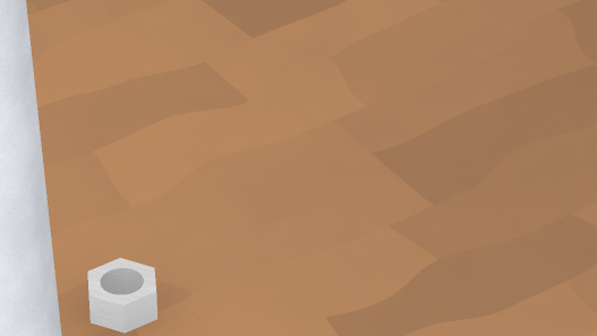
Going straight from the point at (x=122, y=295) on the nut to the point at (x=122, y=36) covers 0.29 meters.
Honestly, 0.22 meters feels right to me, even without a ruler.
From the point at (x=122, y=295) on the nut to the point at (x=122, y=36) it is 0.29 meters.
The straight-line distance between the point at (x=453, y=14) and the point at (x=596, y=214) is 0.23 meters.
